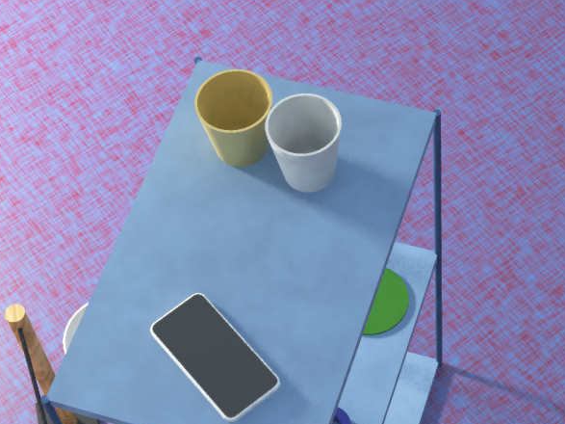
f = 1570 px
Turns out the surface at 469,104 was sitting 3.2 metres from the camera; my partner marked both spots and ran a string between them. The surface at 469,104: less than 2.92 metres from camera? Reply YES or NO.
NO
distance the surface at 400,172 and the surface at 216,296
approx. 0.31 metres
